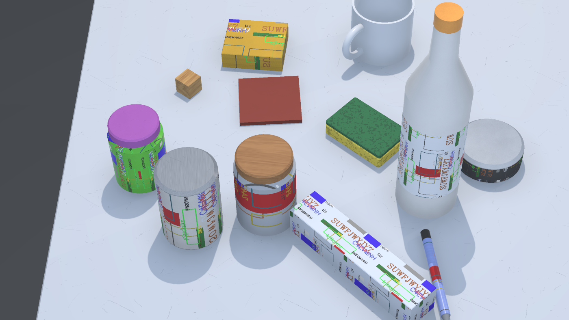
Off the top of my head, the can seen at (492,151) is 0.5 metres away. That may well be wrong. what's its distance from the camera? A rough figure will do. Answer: 1.4 metres.
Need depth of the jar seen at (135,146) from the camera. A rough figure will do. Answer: 1.3 metres.
